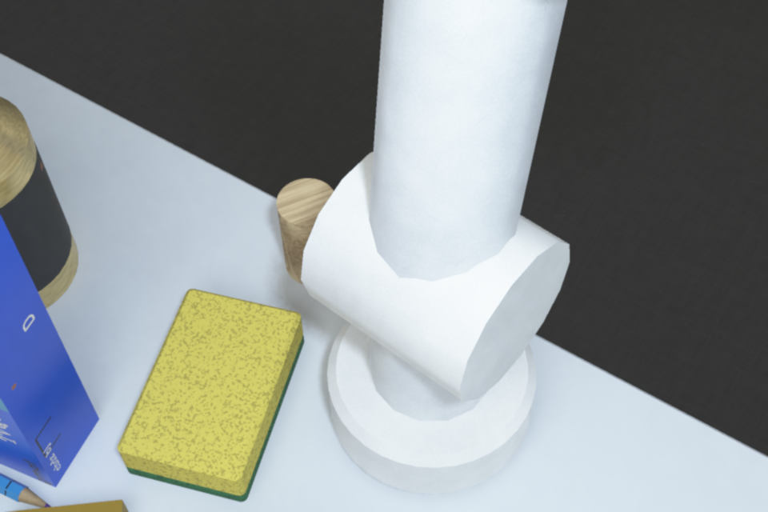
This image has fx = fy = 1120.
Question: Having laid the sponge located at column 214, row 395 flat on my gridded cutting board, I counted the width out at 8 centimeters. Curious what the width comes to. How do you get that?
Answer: Physical size: about 8.0 cm (given)
So the width is 8.0 cm.
